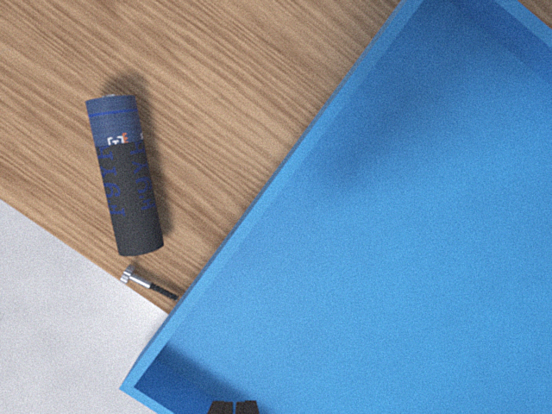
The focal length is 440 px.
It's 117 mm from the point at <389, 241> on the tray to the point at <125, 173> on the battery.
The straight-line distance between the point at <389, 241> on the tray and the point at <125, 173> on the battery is 117 mm.
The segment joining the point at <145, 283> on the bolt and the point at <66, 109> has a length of 84 mm.
